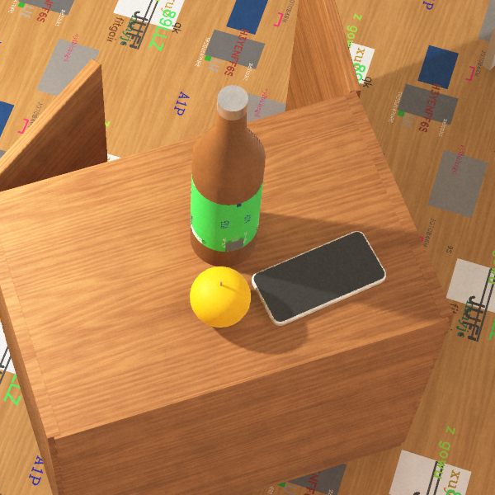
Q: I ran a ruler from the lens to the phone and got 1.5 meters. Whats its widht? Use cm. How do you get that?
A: Distance ≈ 150.0 cm (as stated)
Endpoints: (307, 250), (330, 304)
Apparent size = √((330 − 307)² + (304 − 250)²) = 59 px
Focal length ≈ 1630 px
Physical size = distance × apparent size / focal length = 150.0 × 59 / 1630 = 5.4 cm
